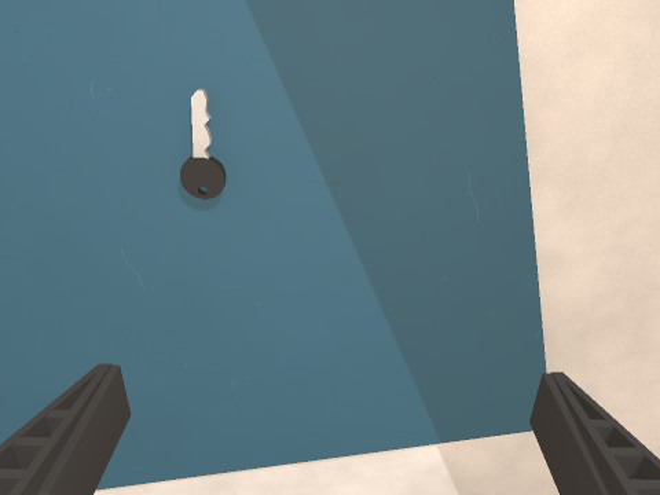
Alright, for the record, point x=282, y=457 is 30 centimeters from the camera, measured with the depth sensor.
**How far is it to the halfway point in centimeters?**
15 centimeters

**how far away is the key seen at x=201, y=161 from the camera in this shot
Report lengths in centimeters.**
20.9 centimeters

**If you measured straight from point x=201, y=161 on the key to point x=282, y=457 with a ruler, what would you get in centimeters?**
18.1 centimeters

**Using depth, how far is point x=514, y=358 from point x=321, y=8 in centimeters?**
18.1 centimeters

